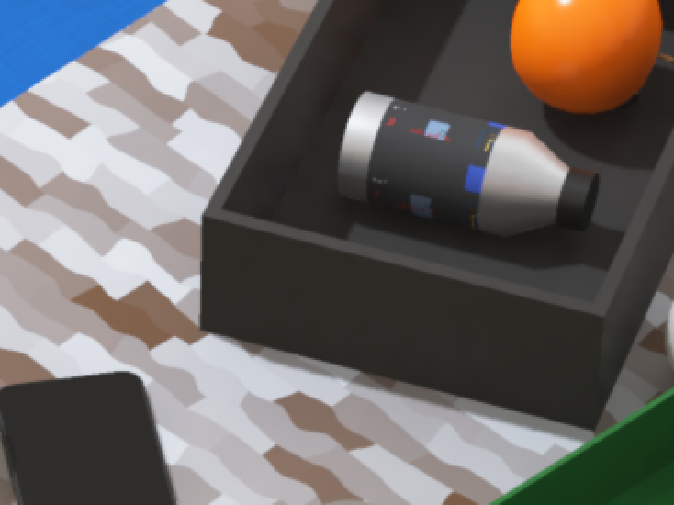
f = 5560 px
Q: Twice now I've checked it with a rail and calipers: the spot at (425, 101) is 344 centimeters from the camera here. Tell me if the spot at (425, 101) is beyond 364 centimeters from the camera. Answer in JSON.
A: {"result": false}
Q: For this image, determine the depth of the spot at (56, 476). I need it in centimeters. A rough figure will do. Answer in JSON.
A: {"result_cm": 318}
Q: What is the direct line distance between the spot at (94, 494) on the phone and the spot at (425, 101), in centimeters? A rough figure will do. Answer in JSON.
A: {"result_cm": 40}
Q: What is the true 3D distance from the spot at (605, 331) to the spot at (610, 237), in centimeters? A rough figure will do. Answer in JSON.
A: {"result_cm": 17}
